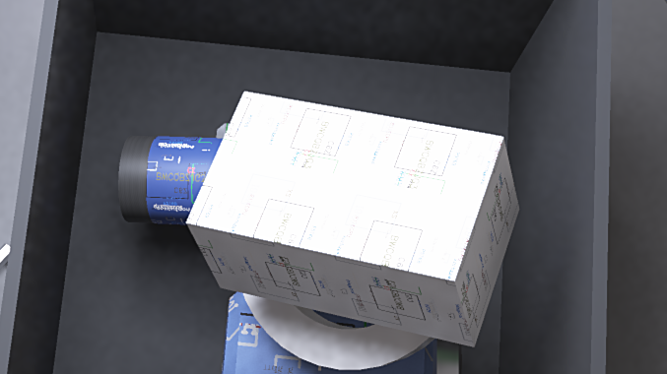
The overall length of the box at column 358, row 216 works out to 140 millimetres.
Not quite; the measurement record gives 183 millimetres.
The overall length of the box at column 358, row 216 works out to 183 millimetres.
